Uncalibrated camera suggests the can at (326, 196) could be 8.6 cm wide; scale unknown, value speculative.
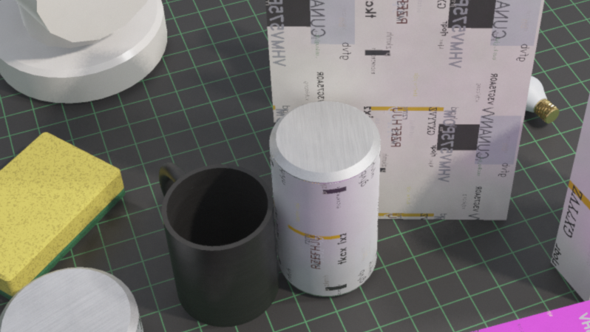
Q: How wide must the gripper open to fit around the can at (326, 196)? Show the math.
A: Depth ≈ 64.8 cm
Endpoints: (273, 198), (378, 198)
Apparent size = 378 − 273 = 105 px
Focal length ≈ 1070 px
True size = depth × apparent size / focal length = 64.8 × 105 / 1070 = 6.4 cm
